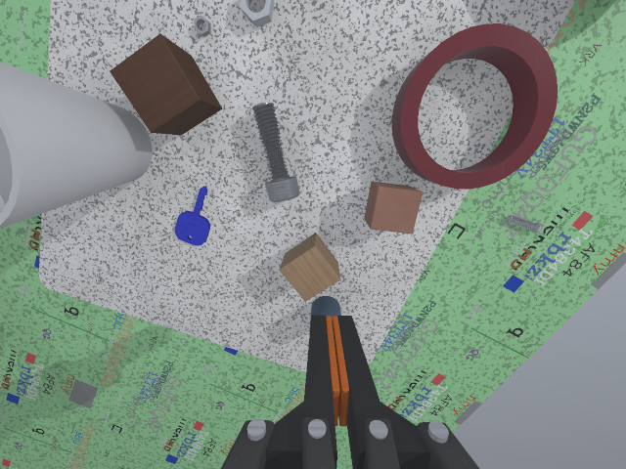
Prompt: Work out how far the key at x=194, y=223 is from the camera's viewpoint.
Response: Depth: 0.226 m.

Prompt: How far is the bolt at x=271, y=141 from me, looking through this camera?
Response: Depth: 0.188 m.

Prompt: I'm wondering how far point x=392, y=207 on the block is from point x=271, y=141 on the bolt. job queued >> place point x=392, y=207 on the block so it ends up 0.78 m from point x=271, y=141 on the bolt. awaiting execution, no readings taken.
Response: Somewhere around 0.098 m.

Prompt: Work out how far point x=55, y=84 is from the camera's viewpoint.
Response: The depth is 0.144 m.

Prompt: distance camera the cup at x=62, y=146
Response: About 0.128 m from the camera.

